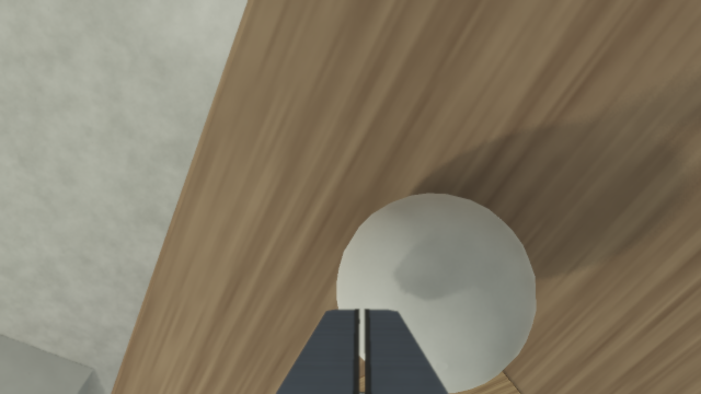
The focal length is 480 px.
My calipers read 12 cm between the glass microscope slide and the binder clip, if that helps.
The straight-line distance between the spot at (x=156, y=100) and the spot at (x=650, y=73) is 109 cm.
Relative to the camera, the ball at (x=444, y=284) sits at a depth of 11.3 cm.
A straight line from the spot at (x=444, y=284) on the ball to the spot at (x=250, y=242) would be 8.4 cm long.
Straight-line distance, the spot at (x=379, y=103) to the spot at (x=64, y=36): 111.8 cm.
